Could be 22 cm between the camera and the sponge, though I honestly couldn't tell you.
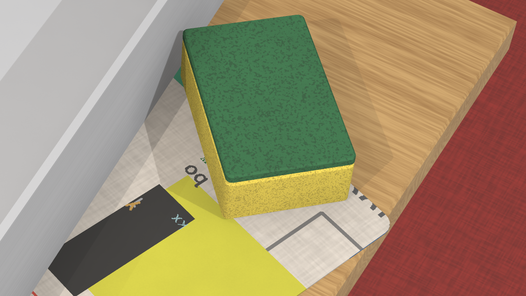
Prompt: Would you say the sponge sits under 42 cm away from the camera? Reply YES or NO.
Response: NO.

